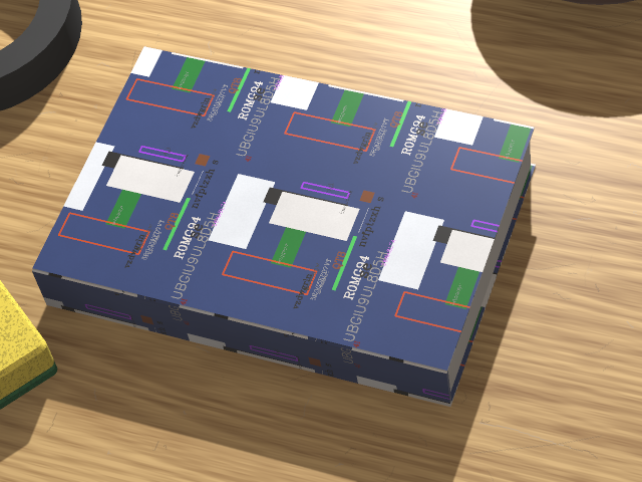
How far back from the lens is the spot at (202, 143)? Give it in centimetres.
about 90.6 centimeters

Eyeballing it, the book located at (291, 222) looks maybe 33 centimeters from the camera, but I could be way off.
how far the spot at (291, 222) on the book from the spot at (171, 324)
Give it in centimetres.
about 7.3 centimeters

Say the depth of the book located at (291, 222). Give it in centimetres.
about 87.4 centimeters

